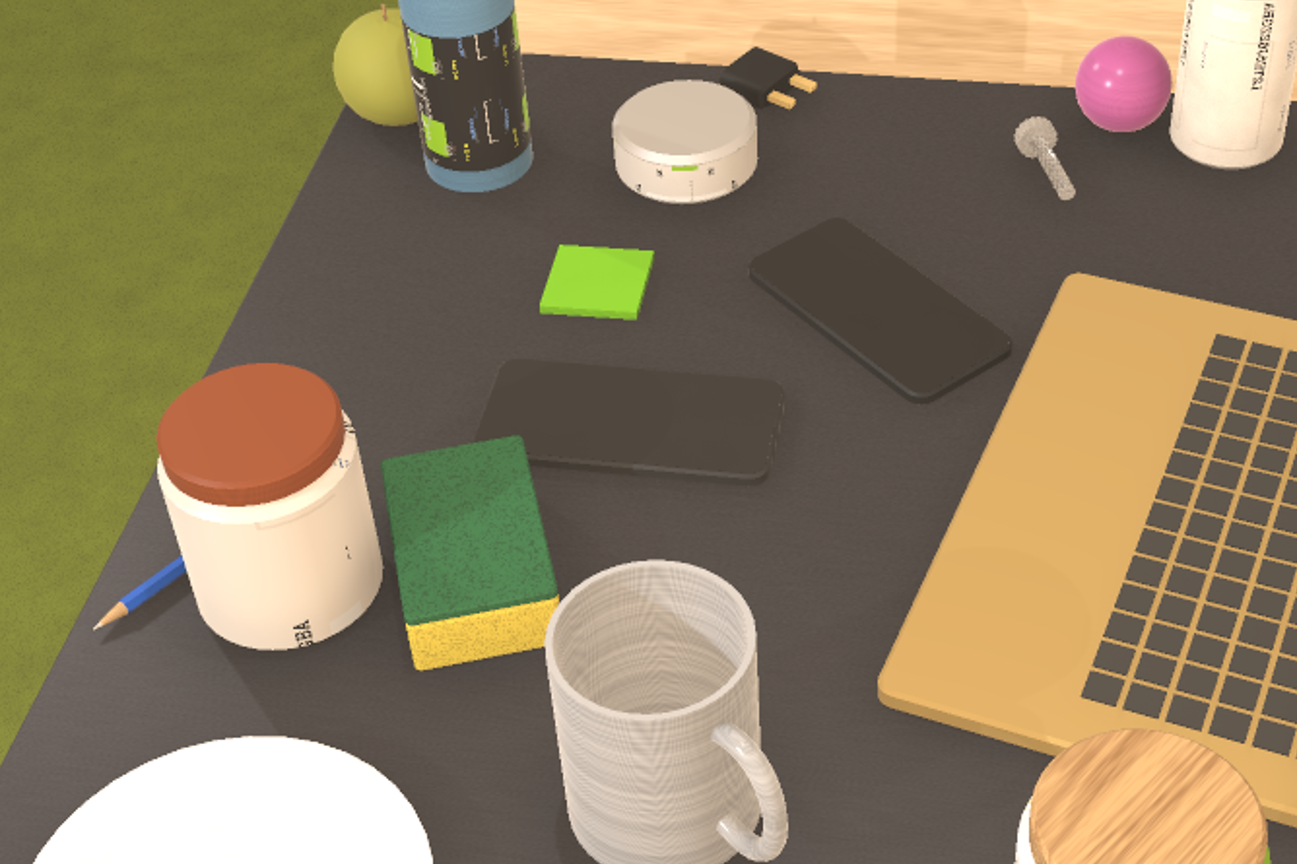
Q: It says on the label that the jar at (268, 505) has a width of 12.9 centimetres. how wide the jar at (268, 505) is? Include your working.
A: Actual span ≈ 12.9 cm (given)
No estimate is needed, so the answer is 12.9 cm.
